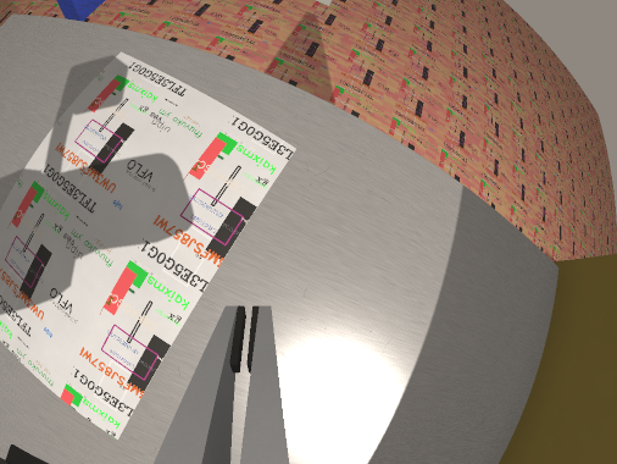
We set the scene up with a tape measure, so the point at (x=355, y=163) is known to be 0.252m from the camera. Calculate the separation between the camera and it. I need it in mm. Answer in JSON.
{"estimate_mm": 252}
